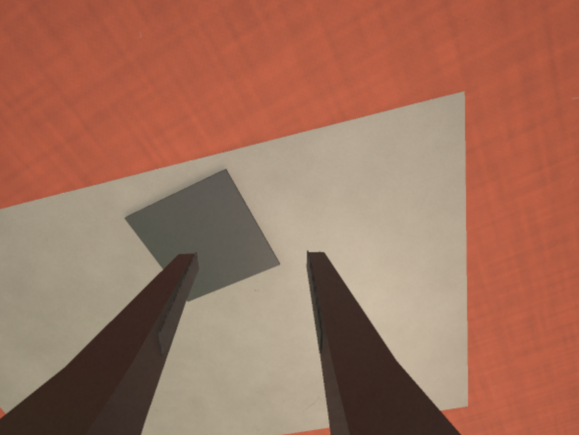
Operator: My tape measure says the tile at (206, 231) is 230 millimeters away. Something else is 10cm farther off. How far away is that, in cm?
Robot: It works out to 33cm.
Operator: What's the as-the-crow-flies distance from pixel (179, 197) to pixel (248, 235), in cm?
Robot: It comes to 5.5cm.
